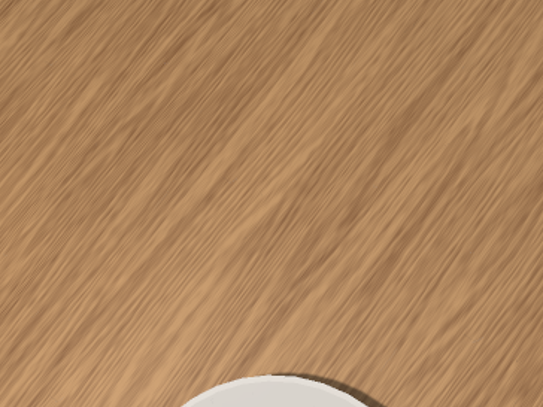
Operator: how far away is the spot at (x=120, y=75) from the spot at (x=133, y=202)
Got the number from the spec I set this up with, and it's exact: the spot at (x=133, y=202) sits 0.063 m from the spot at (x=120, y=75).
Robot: 0.063 m
